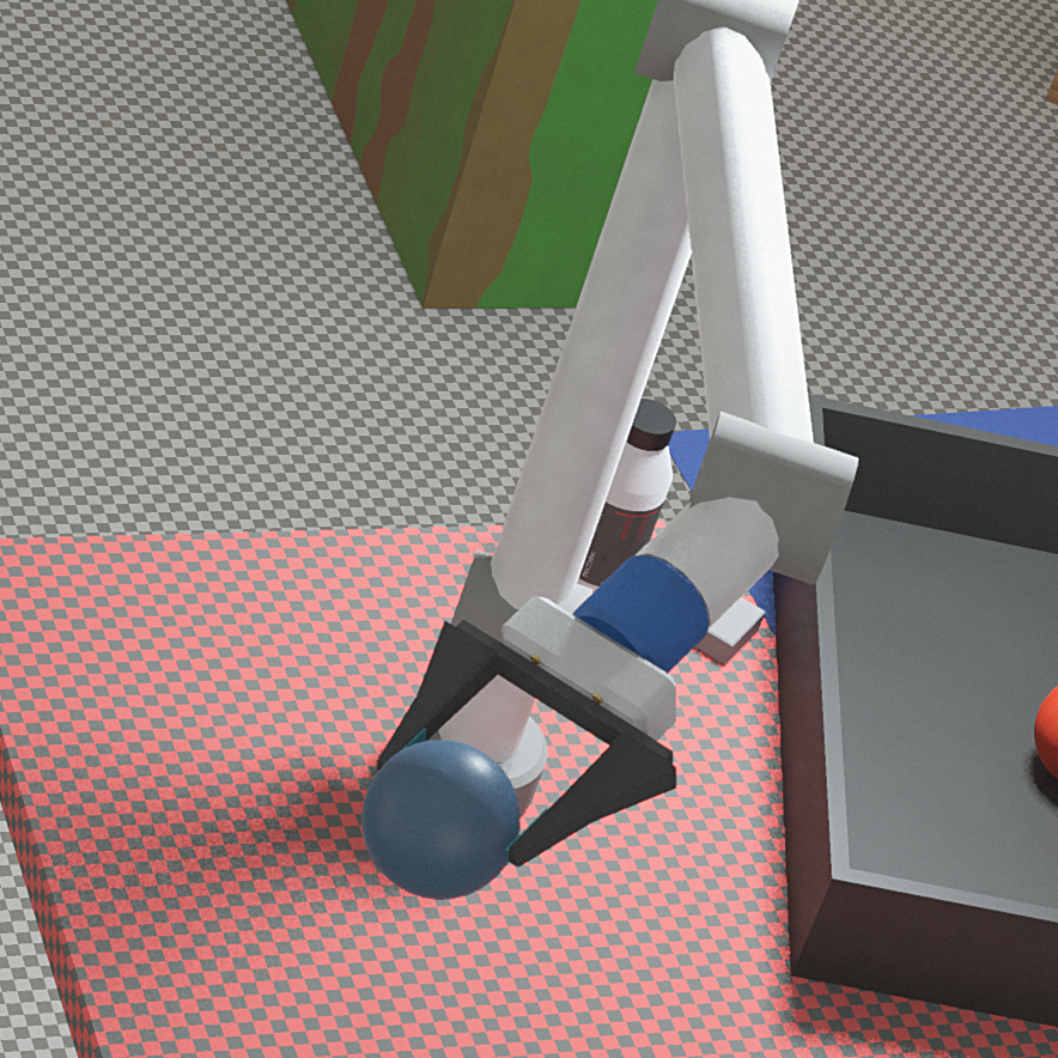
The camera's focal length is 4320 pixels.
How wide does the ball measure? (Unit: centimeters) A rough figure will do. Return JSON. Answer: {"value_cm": 7}
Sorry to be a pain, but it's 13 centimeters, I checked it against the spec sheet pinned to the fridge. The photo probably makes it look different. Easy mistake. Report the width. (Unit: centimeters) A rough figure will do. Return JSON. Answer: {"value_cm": 13}
